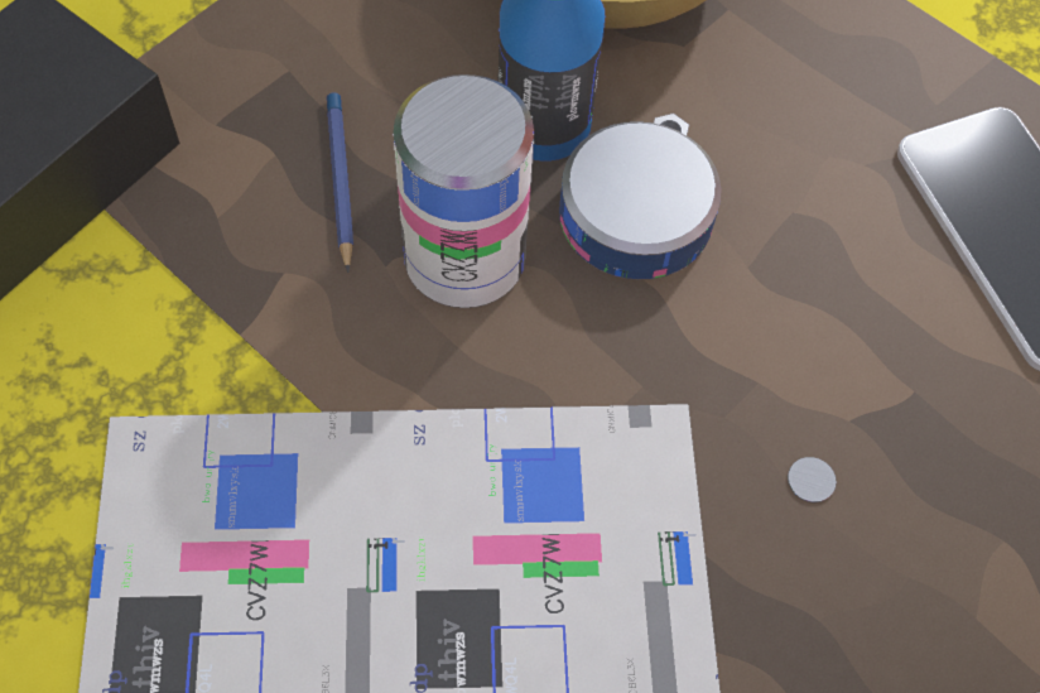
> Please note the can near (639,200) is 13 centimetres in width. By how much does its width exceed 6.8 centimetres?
That would be 6.2 centimetres.
